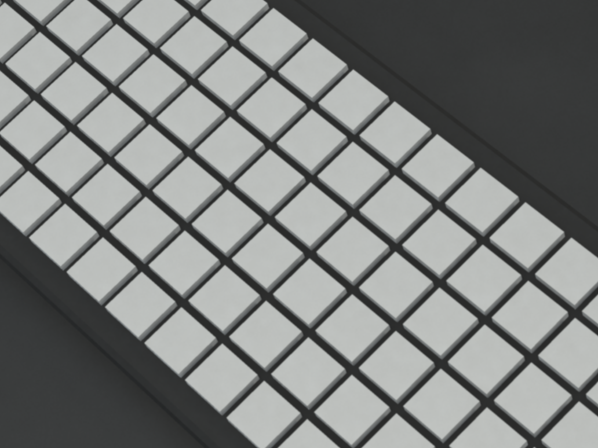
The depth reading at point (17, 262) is 71 centimeters.
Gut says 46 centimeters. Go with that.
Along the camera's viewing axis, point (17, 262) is 71 centimeters out.
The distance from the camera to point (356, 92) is 71 centimeters.
